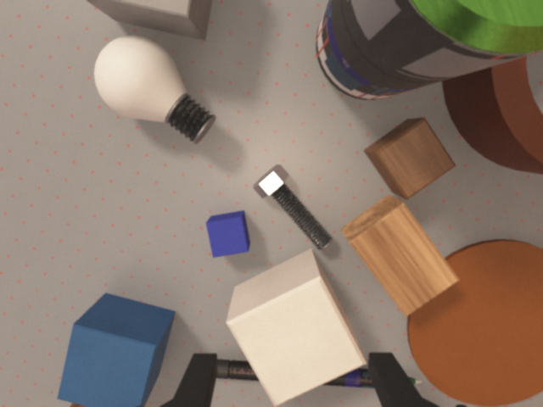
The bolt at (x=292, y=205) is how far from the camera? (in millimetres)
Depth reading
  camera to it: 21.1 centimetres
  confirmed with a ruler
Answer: 211 millimeters
